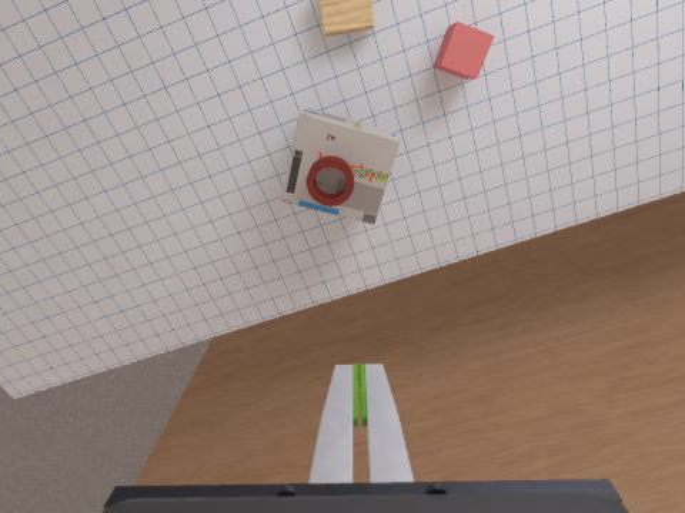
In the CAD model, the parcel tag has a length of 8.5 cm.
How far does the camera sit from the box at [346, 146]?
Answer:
38.1 cm
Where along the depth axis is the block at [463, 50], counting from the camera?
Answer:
38.9 cm
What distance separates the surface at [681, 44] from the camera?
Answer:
41.8 cm
